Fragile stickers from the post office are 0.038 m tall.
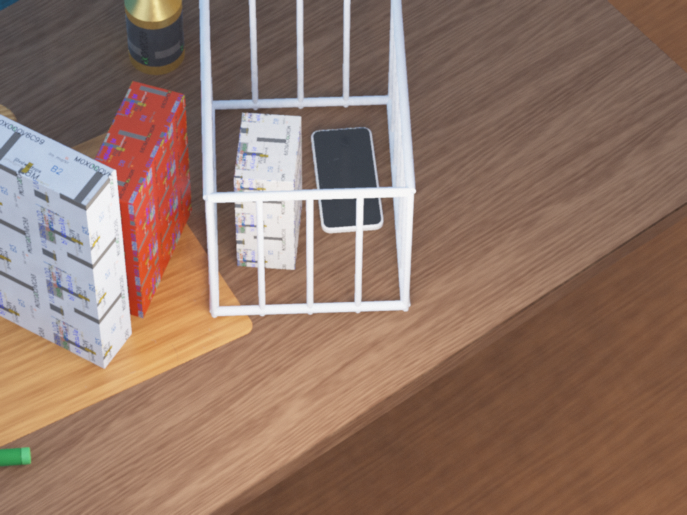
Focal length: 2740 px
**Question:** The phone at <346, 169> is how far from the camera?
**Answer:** approx. 3.14 m

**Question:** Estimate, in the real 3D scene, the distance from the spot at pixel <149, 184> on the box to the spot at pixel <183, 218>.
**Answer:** approx. 0.19 m

